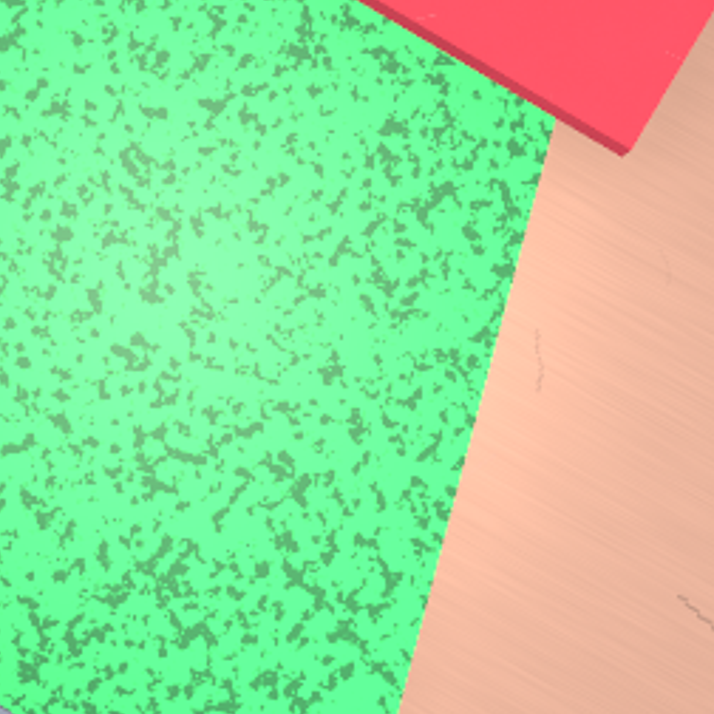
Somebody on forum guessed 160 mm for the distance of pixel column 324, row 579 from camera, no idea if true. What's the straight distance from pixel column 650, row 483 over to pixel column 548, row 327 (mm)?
~34 mm
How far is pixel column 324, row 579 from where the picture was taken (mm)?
~200 mm
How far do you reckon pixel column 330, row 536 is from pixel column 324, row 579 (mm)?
~8 mm
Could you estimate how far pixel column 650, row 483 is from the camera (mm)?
~201 mm
